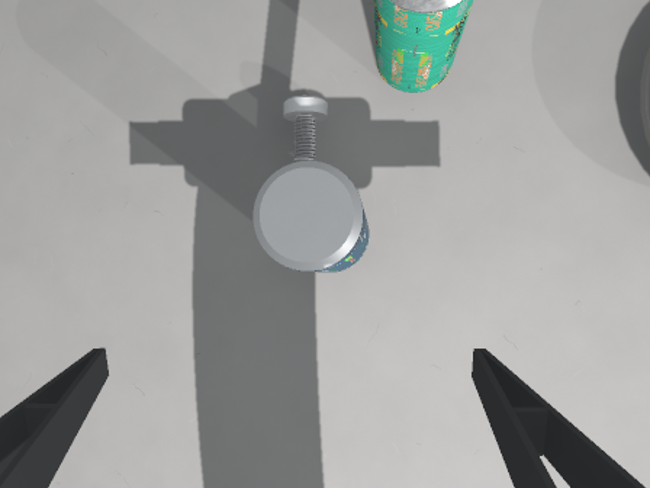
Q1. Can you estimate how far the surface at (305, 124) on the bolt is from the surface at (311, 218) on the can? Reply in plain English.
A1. I'd say 5.4 inches.

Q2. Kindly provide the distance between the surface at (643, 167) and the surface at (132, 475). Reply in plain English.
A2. Close to 15.9 inches.

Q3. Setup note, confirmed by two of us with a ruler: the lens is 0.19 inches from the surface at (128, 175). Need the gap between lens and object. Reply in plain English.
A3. It looks closer to 16.7 inches, so I'd double-check that 0.19 inches.

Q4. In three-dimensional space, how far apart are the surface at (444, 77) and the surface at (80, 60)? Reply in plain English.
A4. Looks like 10.8 inches.

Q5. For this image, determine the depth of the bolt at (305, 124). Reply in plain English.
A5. Depth: 15.4 inches.

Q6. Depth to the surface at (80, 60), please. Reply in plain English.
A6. Approximately 17 inches.

